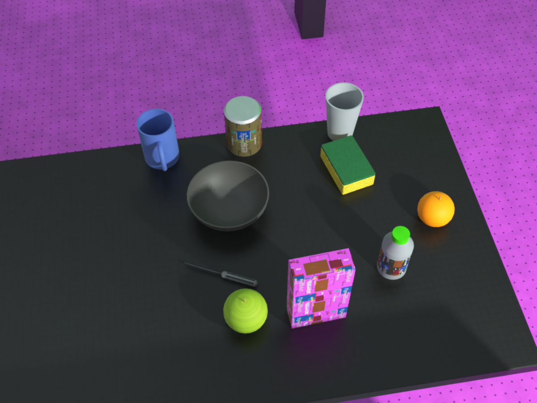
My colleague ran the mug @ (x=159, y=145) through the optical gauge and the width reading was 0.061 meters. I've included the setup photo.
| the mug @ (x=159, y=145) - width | 0.061 meters |
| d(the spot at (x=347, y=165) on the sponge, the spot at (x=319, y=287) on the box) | 0.307 meters |
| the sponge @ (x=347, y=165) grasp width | 0.068 meters |
